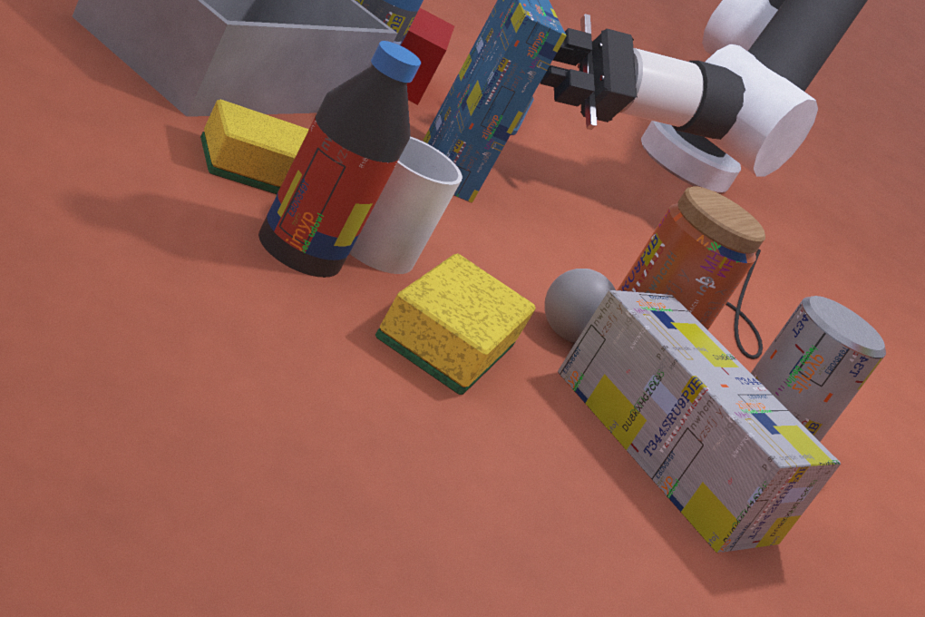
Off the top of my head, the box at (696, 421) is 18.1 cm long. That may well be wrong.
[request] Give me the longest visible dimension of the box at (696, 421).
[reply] about 19.5 cm
